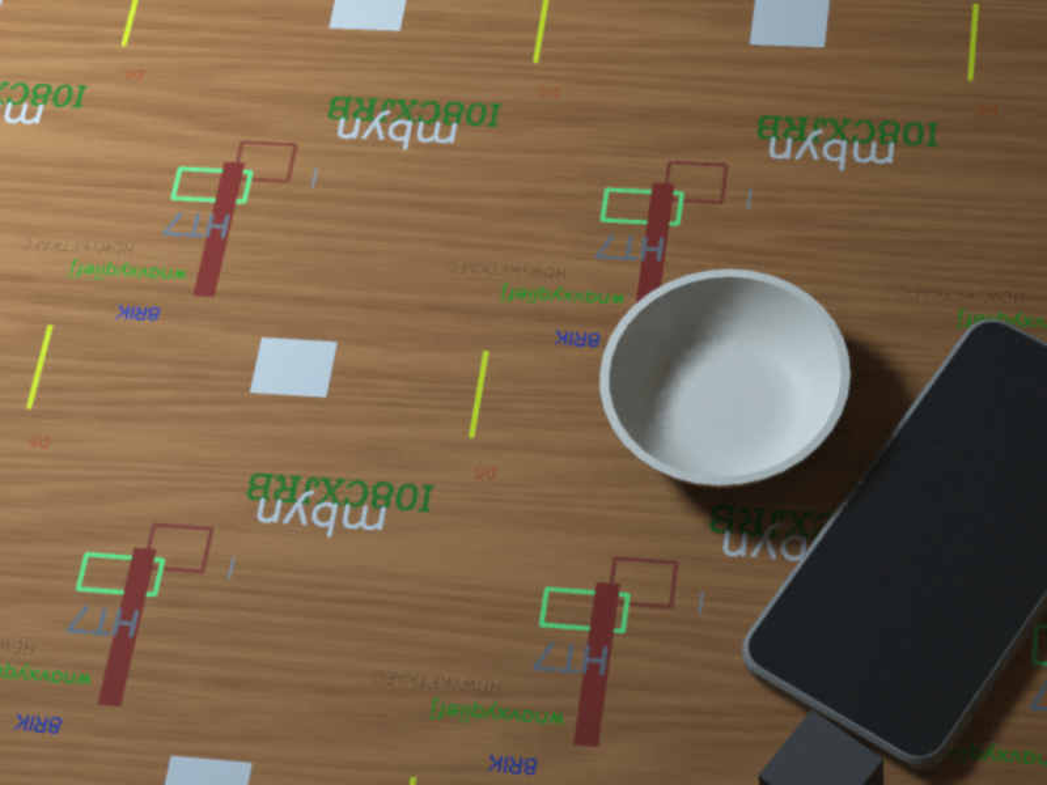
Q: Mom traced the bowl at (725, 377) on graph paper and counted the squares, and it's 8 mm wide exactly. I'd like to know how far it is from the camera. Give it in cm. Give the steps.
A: 8 mm can't be right, so I'll go by the picture.
Actual size ≈ 8.1 cm
Endpoints: (600, 387), (848, 368)
Size in the image = √((848 - 600)² + (387 - 368)²) = 249 px
Focal length ≈ 2740 px
Depth = focal length × actual size / size in the image = 2740 × 8.1 / 249 = 89.1 cm
